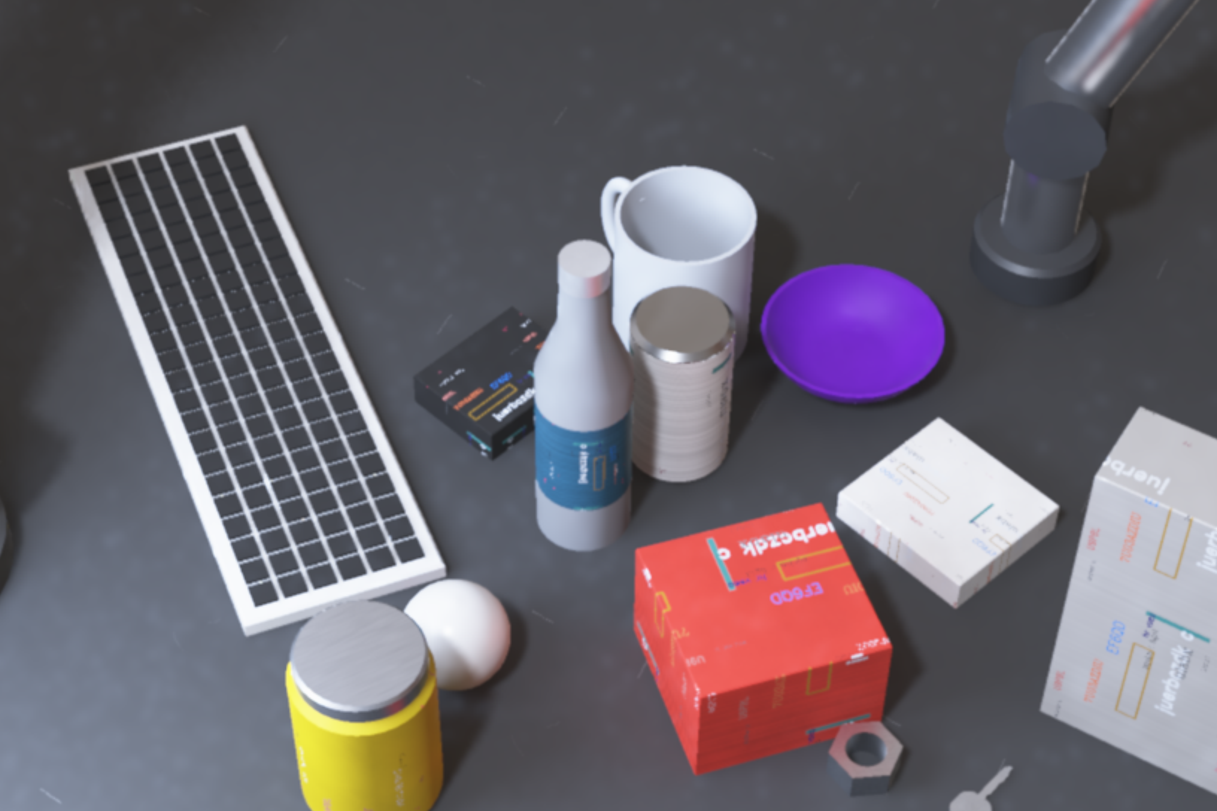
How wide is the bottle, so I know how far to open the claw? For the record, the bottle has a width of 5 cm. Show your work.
Actual size ~ 5.0 cm (as stated)
There's nothing to calculate: the width is 5.0 cm.
